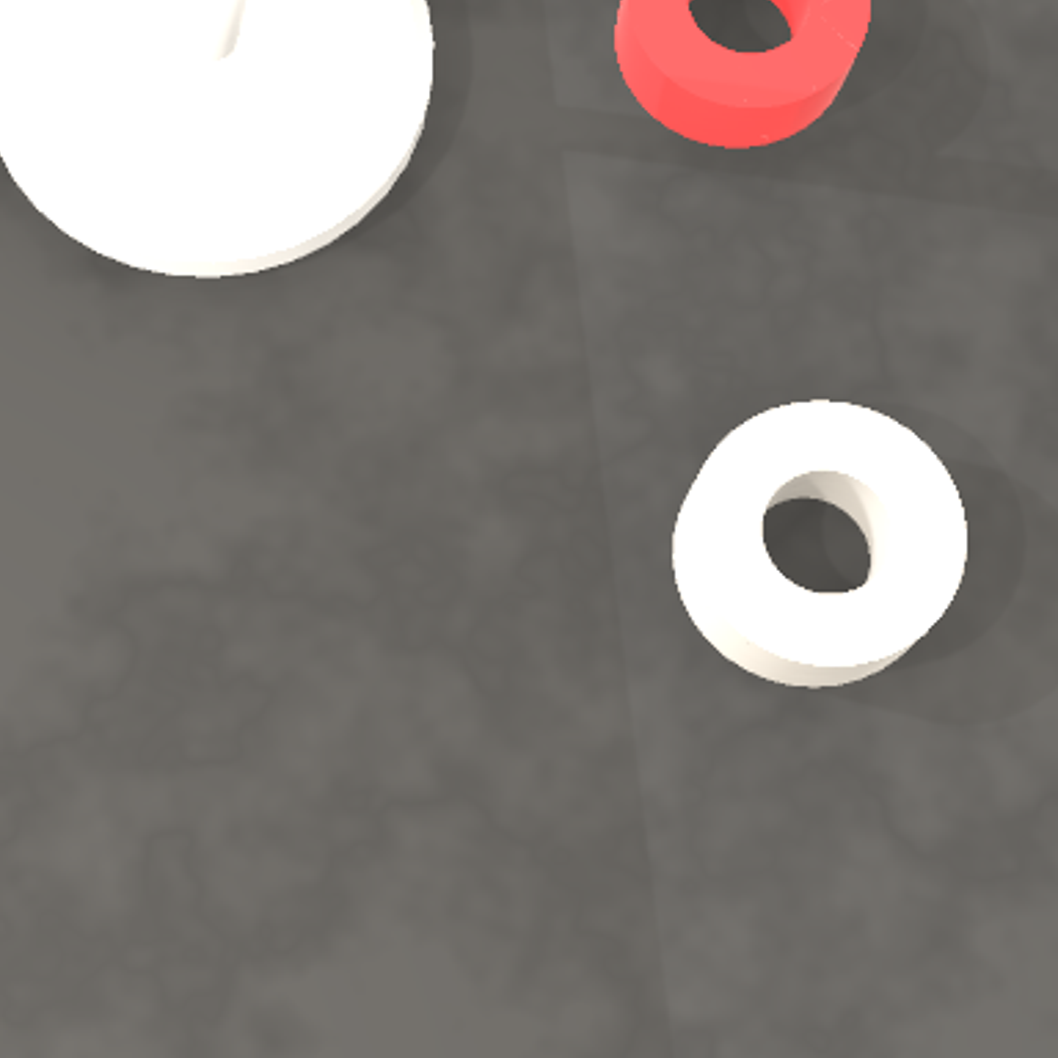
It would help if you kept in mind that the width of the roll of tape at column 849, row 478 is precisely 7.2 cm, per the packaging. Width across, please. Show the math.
Real span ≈ 7.2 cm (your figure)
No estimate is needed, so the answer is 7.2 cm.
